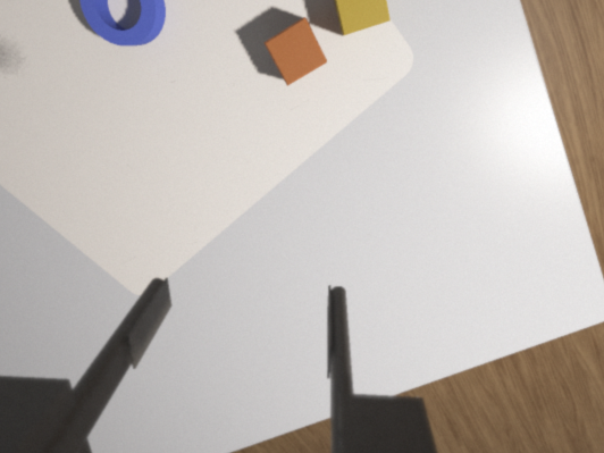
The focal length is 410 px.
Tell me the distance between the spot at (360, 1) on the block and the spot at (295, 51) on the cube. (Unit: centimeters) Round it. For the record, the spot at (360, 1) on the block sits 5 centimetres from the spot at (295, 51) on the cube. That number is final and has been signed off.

5 centimetres

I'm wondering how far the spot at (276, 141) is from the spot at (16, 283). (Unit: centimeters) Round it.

~30 centimetres

